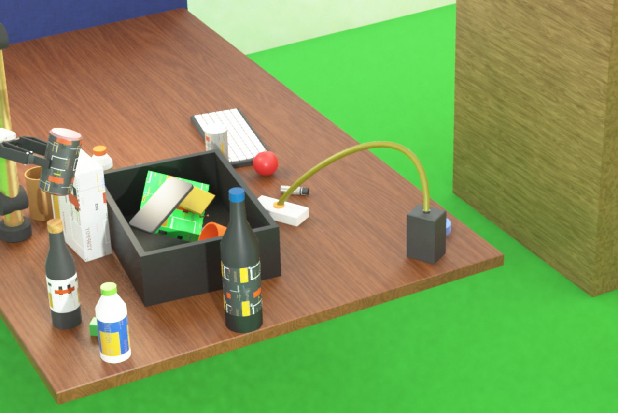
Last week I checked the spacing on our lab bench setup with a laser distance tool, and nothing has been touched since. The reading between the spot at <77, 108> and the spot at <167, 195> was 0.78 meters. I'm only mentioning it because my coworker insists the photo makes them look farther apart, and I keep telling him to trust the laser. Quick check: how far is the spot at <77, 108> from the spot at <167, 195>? According to the information above, 0.78 meters.
